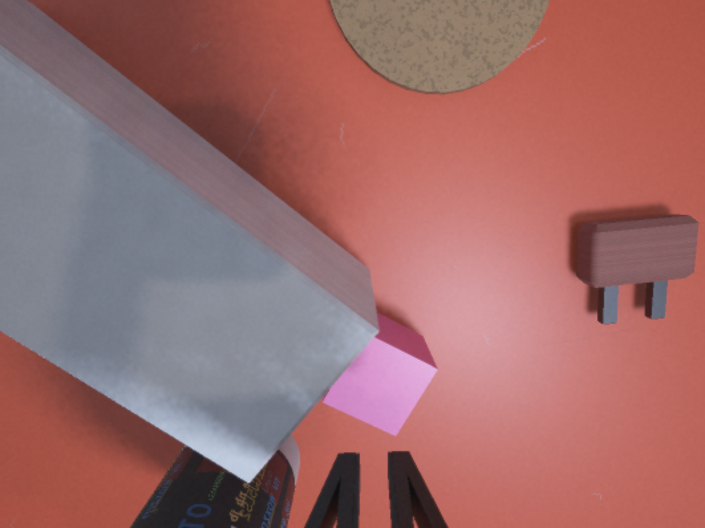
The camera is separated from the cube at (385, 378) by 13.5 centimetres.
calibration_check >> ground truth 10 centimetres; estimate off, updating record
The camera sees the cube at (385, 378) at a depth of 10 centimetres.
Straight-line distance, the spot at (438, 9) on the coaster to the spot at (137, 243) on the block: 9.6 centimetres.
